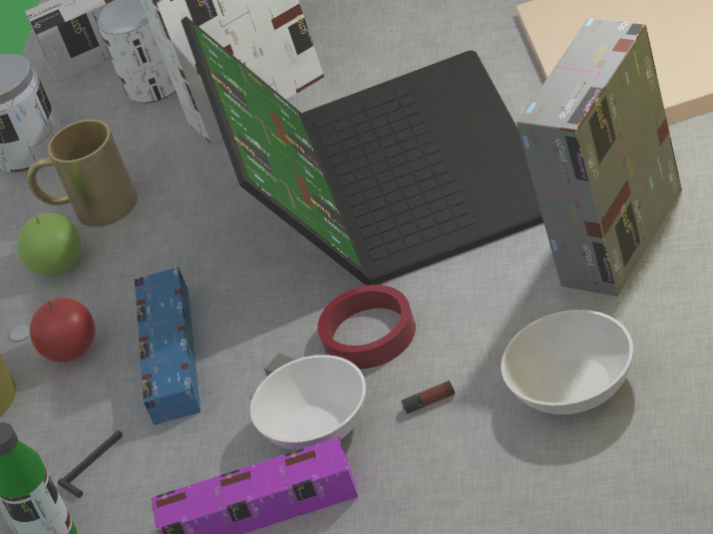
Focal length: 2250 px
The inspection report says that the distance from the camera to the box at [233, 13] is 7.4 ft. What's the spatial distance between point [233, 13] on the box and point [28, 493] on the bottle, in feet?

2 ft

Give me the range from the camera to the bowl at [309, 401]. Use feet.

6.5 ft

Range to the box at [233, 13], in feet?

7.4 ft

